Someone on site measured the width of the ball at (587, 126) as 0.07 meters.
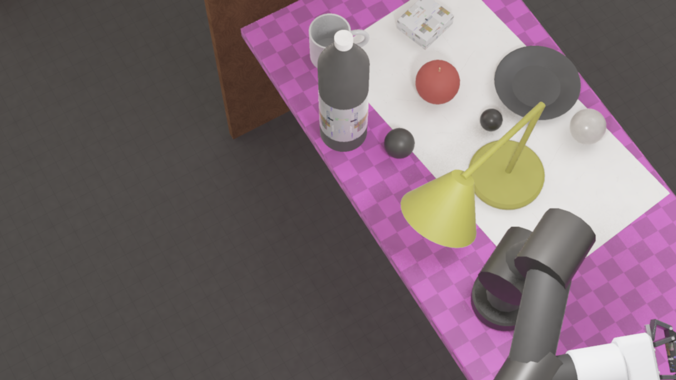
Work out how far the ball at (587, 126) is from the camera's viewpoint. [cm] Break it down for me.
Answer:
Real size = 7.0 cm (your figure)
Endpoints: (574, 139), (600, 113)
Size in the image = sqrt((600 - 574)^2 + (139 - 113)^2) = 37 px
Focal length: about 1140 px
Depth = focal length * real size / size in the image = 1140 * 7.0 / 37 = 215.7 cm
